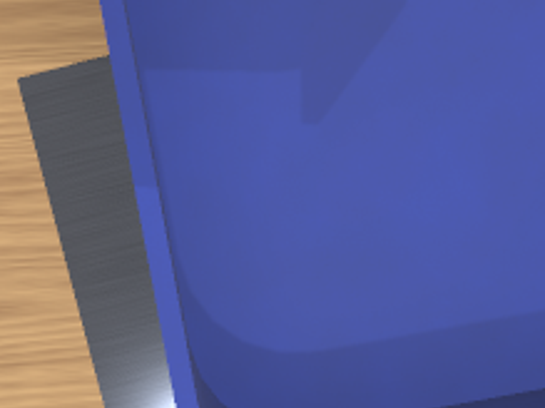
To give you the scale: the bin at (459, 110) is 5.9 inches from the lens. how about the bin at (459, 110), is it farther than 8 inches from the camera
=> nope
